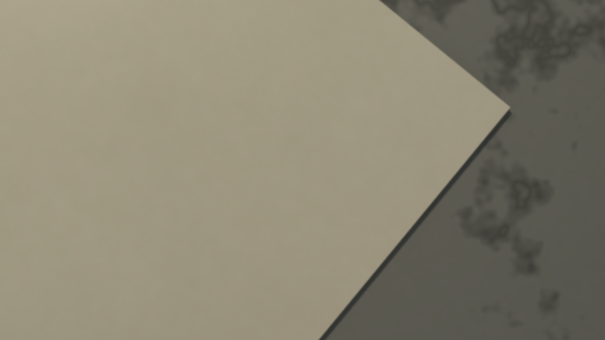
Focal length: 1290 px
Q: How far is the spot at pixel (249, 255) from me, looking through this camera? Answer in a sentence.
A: The distance from the camera to the spot at pixel (249, 255) is 274 mm.
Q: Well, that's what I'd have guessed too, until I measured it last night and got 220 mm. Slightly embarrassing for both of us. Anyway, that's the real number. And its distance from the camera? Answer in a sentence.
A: The range from the camera to the spot at pixel (249, 255) is 220 mm.
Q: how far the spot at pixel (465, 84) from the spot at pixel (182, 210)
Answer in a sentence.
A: As the crow flies, the spot at pixel (465, 84) to the spot at pixel (182, 210) is 53 mm.
